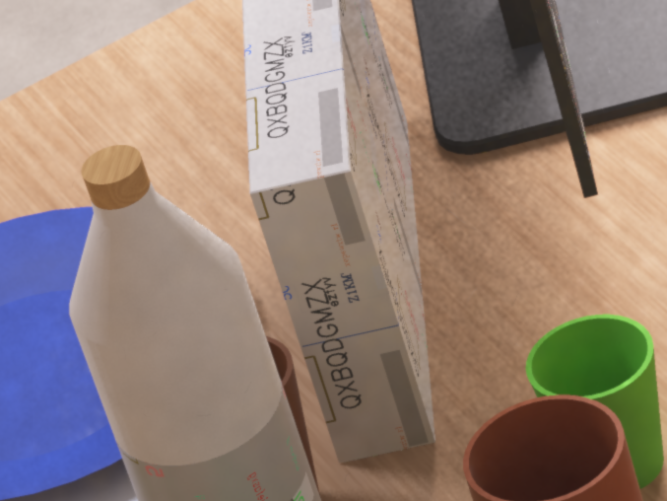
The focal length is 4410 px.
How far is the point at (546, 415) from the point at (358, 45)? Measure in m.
Around 0.29 m.
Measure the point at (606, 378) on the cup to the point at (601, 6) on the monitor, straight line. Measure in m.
Around 0.38 m.
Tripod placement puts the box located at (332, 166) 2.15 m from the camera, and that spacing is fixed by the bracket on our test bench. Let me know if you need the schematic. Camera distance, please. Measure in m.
2.15 m.
